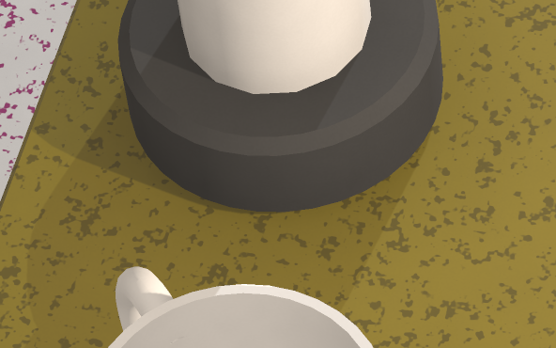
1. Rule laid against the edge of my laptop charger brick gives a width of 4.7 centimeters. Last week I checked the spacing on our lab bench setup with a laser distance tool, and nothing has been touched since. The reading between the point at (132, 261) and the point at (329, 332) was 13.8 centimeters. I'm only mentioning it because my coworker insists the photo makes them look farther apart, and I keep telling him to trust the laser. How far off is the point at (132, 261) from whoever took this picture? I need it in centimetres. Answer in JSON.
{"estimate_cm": 101.8}
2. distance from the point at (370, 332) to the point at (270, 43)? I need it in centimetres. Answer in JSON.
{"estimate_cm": 9}
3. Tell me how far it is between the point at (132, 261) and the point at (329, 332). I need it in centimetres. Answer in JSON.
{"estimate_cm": 13.8}
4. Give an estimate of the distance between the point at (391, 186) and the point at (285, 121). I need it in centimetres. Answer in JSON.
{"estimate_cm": 4.5}
